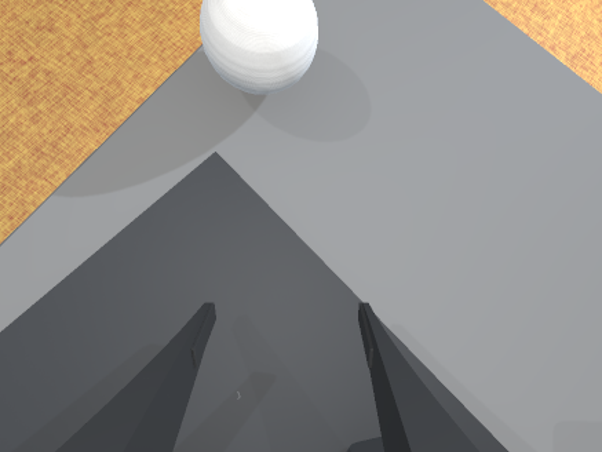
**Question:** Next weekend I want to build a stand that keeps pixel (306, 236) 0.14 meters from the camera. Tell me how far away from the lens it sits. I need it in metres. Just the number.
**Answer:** 0.177

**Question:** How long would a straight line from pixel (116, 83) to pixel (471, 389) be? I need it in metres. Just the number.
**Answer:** 0.911

